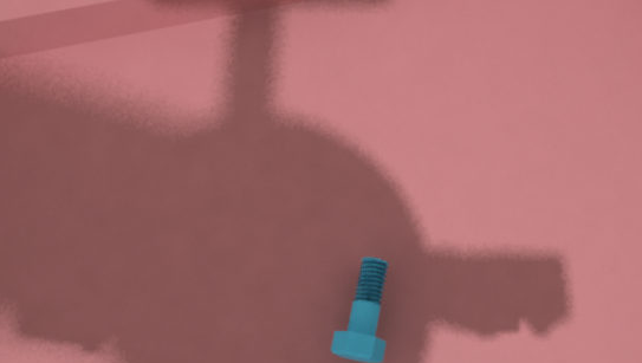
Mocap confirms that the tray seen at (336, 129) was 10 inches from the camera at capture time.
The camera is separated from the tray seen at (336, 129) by 10 inches.
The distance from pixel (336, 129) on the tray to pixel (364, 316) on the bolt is 3 inches.
